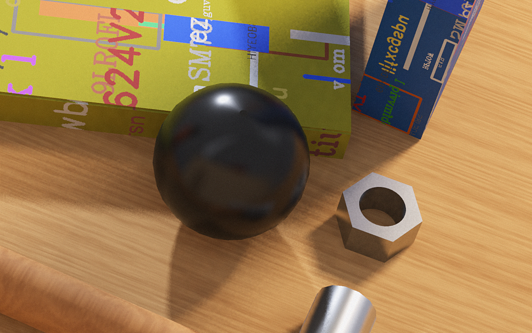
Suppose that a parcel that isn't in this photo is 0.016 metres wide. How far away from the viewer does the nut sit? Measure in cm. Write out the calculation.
Physical size ≈ 3.7 cm
Endpoints: (339, 203), (418, 231)
Size in the image = √((418 − 339)² + (231 − 203)²) = 84 px
Focal length ≈ 1810 px
Distance from the camera = focal length × physical size / size in the image = 1810 × 3.7 / 84 = 79.7 cm
